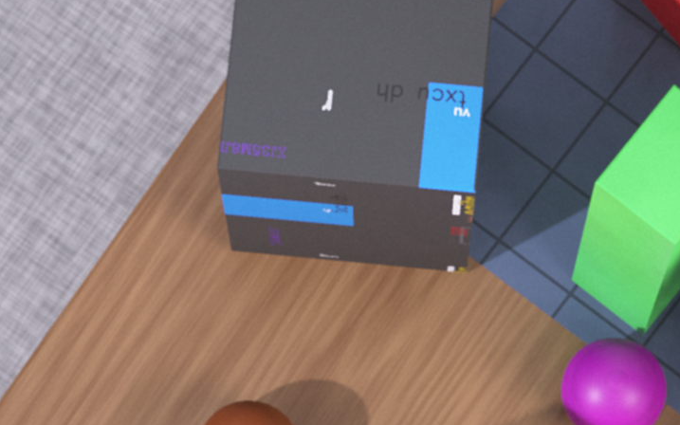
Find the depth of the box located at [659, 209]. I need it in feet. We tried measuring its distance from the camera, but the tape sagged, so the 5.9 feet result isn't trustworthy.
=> The box located at [659, 209] sits about 4.8 feet away.
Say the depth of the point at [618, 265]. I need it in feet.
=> It's about 5.2 feet away.
